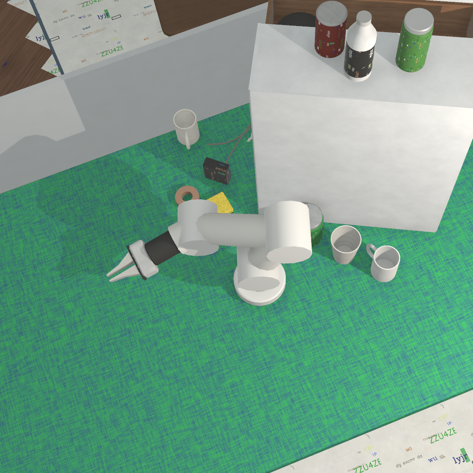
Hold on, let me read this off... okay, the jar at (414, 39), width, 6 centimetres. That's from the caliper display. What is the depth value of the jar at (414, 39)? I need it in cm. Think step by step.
Physical size ≈ 6.0 cm (as stated)
Edges: (400, 36), (429, 43)
Apparent size = √((429 - 400)² + (43 - 36)²) = 30 px
Focal length ≈ 860 px
Depth = focal length × physical size / apparent size = 860 × 6.0 / 30 = 172.0 cm
